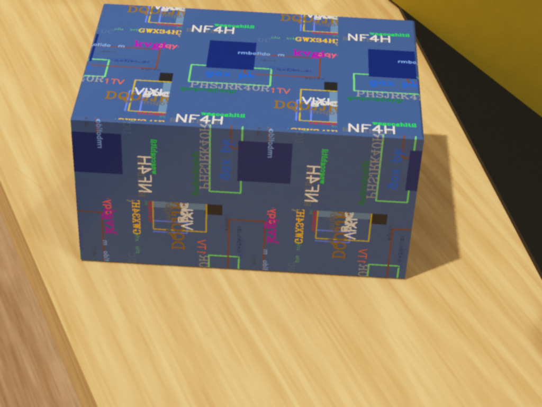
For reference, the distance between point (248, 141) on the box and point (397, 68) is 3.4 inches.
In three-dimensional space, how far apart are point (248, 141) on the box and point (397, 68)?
3.4 inches.
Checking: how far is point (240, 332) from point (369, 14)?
11.6 inches.
